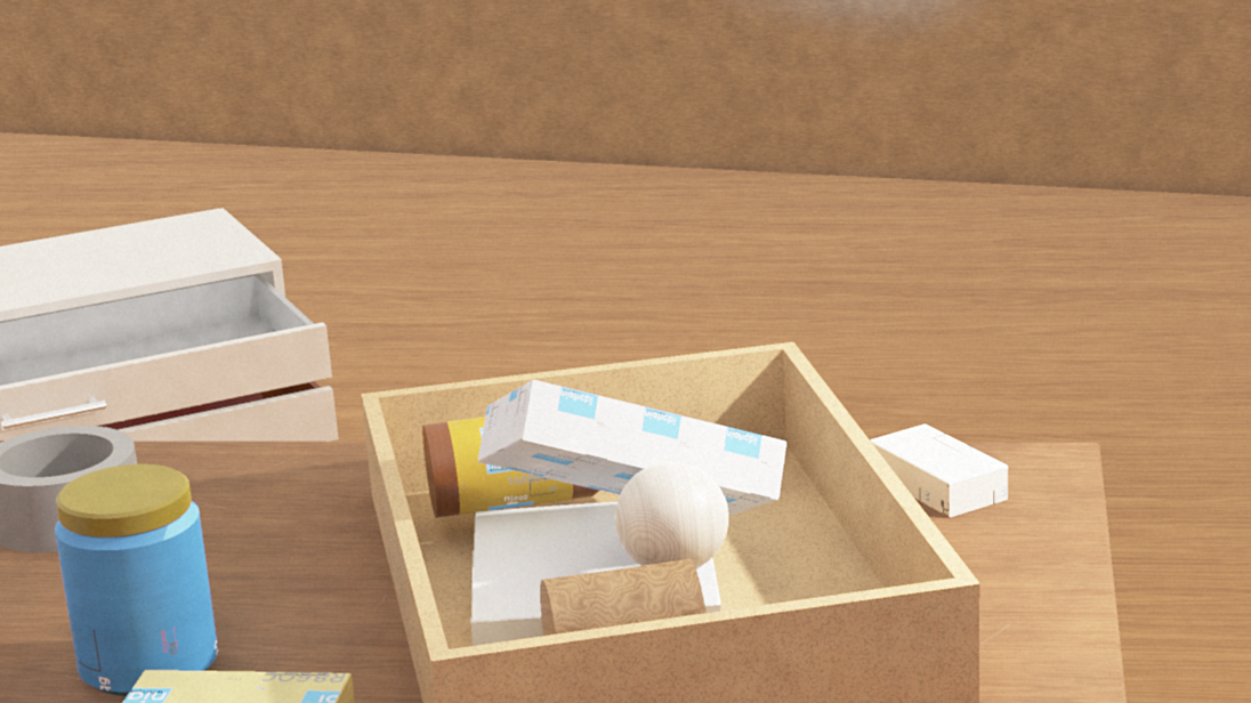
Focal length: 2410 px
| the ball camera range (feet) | 5 |
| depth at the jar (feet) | 4 |
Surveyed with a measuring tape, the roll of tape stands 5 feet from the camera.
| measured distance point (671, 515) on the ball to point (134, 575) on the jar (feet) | 1 |
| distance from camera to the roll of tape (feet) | 5 |
